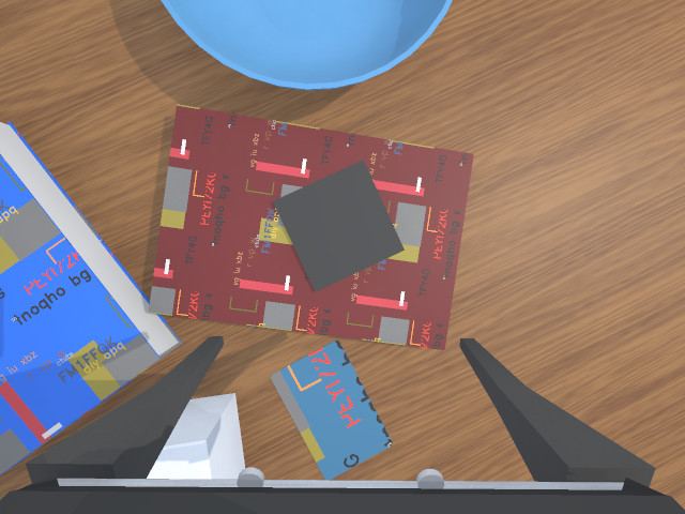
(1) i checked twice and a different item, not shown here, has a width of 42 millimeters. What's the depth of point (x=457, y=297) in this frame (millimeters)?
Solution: 226 millimeters.
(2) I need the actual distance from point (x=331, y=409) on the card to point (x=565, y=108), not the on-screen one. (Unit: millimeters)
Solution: 274 millimeters.
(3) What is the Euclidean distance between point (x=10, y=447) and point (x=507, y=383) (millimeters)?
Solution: 265 millimeters.
